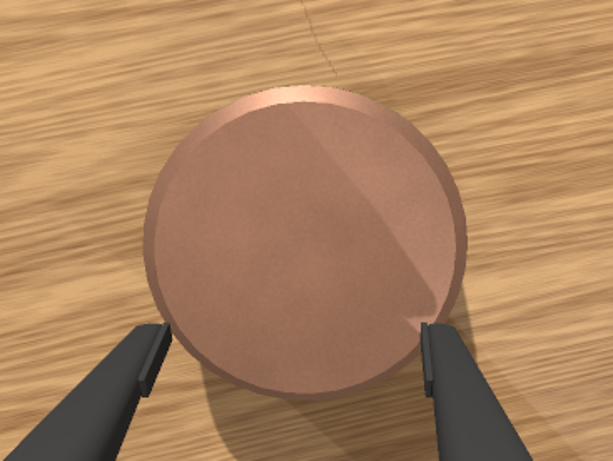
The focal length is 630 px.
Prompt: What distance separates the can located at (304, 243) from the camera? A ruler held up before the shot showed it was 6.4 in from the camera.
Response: 6.4 in

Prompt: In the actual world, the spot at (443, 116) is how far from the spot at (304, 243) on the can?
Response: 2.4 in

